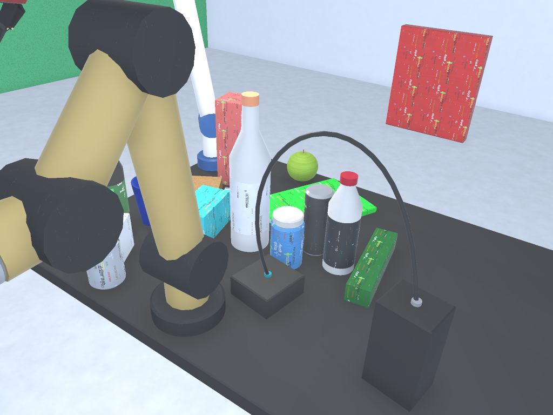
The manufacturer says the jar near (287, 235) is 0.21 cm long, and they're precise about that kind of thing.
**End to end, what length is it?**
About 10.3 cm, going by the photo. Is 0.21 cm a typo?

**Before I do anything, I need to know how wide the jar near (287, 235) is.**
~5.8 cm.

